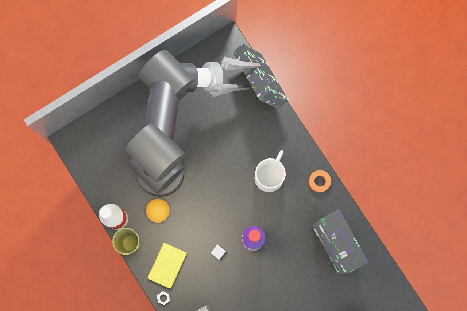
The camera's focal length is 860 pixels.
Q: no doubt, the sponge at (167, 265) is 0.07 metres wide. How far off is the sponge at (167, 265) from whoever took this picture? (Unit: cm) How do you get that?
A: Physical size ≈ 7.0 cm (from the question)
Edge pixels: (155, 260), (179, 271)
Size in the image = √((179 − 155)² + (271 − 260)²) = 26 px
Depth = focal length × physical size ÷ size in the image = 860 × 7.0 ÷ 26 = 231.5 cm
